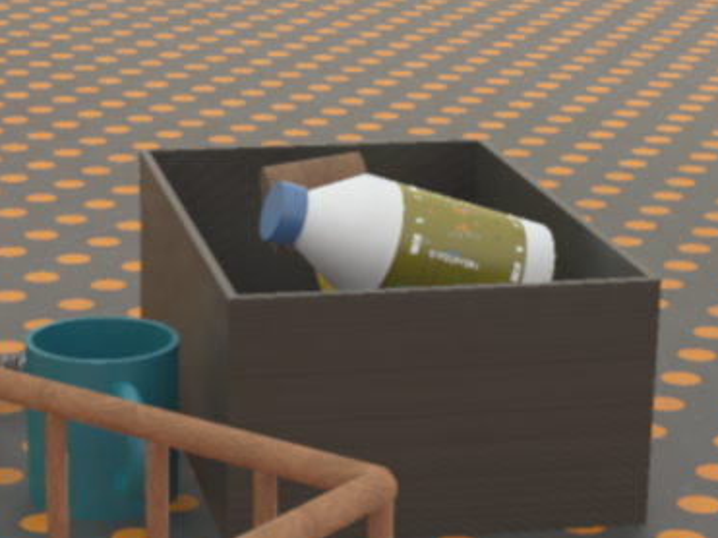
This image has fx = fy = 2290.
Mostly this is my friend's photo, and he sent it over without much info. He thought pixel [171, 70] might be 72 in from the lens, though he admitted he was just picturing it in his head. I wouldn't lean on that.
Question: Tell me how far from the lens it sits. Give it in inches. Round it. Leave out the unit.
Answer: 84

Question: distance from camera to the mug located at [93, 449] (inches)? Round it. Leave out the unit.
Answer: 42

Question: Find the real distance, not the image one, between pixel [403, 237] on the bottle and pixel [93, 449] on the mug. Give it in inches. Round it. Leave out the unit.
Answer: 7

